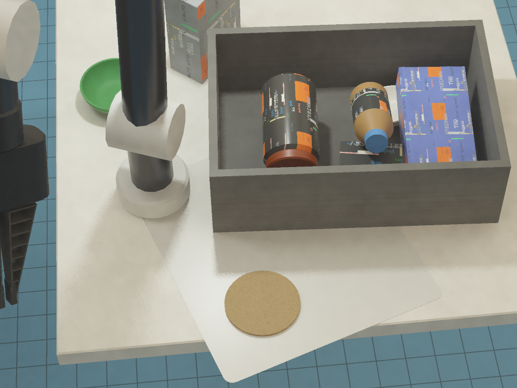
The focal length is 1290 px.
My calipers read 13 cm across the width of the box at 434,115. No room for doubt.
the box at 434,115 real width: 13 cm
